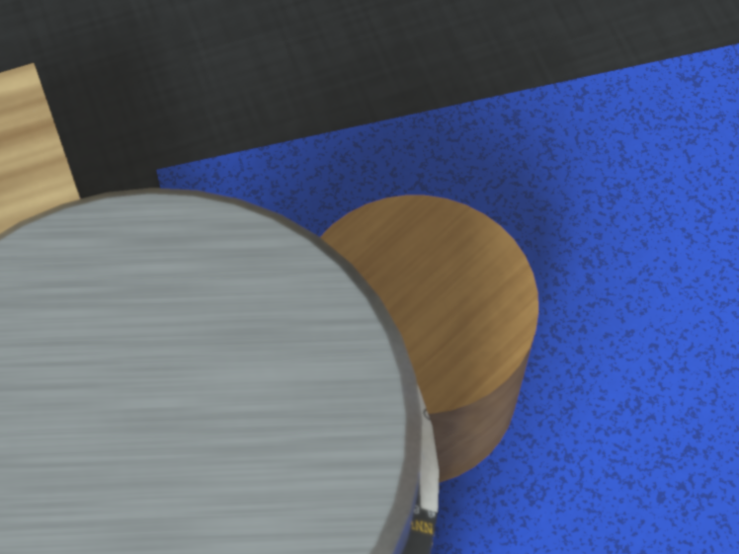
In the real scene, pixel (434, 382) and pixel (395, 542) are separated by 7.6 cm, point to point.
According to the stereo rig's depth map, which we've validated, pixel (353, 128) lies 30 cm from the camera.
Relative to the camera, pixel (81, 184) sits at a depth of 29.4 cm.
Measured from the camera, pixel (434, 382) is 23.5 cm away.
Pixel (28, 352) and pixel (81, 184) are 12.9 cm apart.
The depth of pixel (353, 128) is 30 cm.
